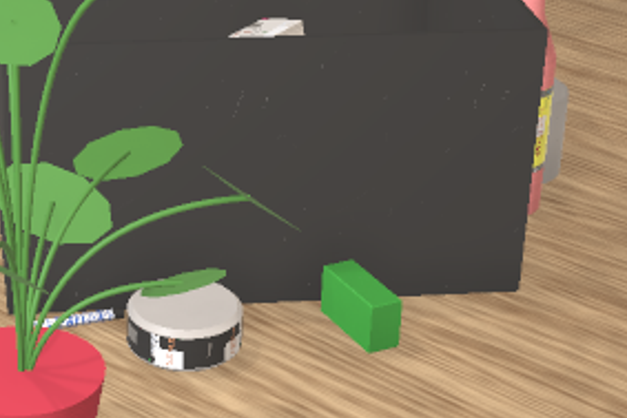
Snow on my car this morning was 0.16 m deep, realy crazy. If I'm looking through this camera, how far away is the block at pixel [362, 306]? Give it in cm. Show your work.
Physical span ≈ 4.5 cm
Edges: (342, 328), (379, 284)
Apparent span = √((379 − 342)² + (328 − 284)²) = 57 px
Focal length ≈ 1790 px
Distance = focal length × physical span / apparent span = 1790 × 4.5 / 57 = 141.3 cm
